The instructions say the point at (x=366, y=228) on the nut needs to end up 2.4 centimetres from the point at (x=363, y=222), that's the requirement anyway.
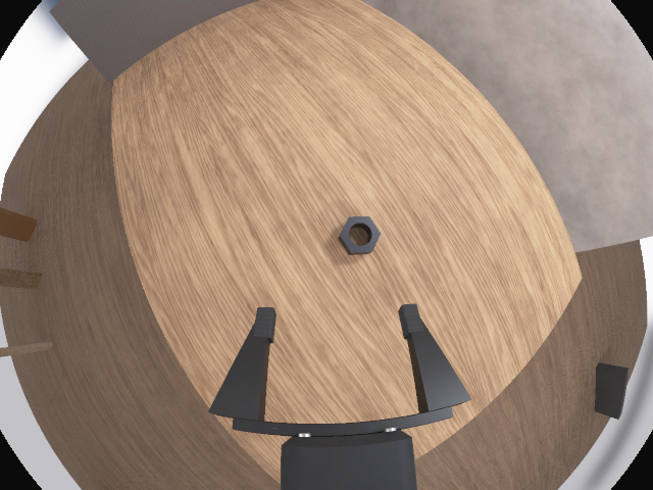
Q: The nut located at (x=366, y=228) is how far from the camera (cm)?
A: around 25.2 centimetres
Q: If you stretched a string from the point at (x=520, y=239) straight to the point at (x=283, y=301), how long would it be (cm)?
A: around 35.3 centimetres
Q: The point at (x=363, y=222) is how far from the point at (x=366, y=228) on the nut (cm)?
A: around 1.1 centimetres
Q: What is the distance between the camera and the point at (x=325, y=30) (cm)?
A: around 32.5 centimetres
